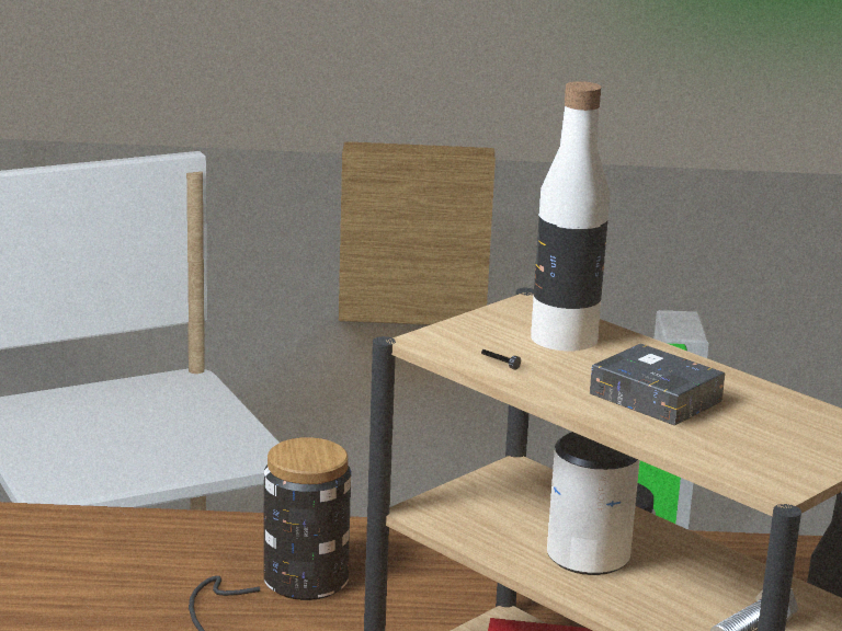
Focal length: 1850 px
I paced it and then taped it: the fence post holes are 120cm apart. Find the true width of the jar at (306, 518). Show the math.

Distance from the camera: about 189.2 cm
Edge pixels: (265, 518), (349, 519)
Size in pixels = sqrt((349 - 265)^2 + (519 - 518)^2) = 84 px
Real size = distance from the camera * size in pixels / focal length = 189.2 * 84 / 1850 = 8.6 cm
